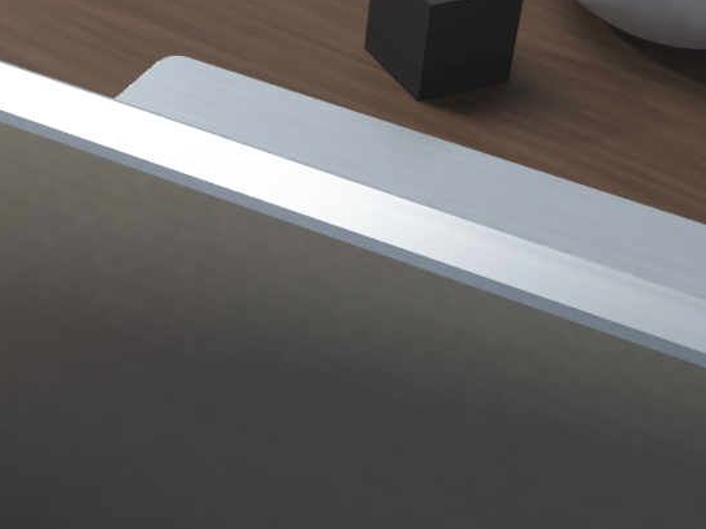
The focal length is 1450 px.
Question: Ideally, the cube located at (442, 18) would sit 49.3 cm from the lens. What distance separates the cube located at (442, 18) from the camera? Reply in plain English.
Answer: Roughly 55.2 cm.

